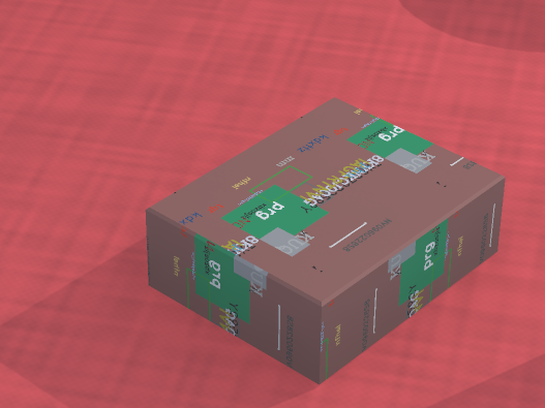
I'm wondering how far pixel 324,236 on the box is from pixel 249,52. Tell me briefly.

149 millimetres or so.

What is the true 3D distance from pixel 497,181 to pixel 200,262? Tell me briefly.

roughly 88 millimetres

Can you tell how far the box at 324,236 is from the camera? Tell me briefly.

466 millimetres or so.

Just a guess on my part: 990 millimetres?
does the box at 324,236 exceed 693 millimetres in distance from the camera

no

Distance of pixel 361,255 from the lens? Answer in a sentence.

I'd estimate 458 millimetres.

